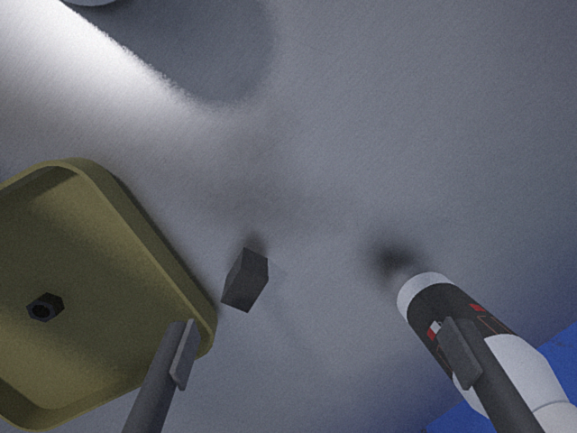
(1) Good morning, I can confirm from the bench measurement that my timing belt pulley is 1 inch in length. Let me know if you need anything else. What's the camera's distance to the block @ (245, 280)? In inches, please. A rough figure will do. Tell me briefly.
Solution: The depth is 6 inches.
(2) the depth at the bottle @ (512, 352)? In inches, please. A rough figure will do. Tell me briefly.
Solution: Approximately 5 inches.
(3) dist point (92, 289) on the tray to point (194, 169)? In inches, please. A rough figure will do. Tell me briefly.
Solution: My estimate is 4 inches.
